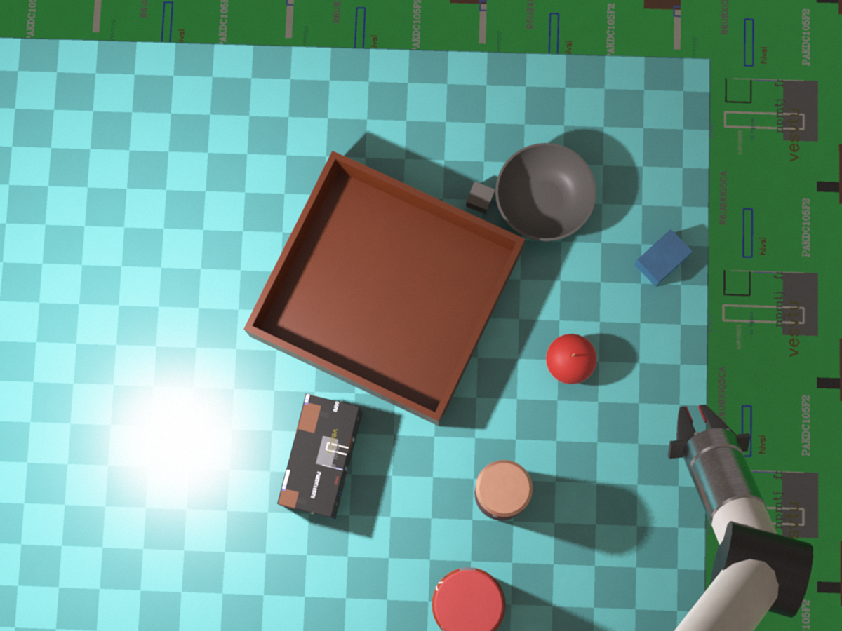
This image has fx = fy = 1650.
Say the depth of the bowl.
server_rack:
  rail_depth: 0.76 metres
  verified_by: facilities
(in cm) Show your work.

Actual size ≈ 12.5 cm
Edge pixels: (495, 192), (596, 192)
Size in the image = 596 − 495 = 101 px
Depth = focal length × actual size ÷ size in the image = 1650 × 12.5 ÷ 101 = 204.2 cm
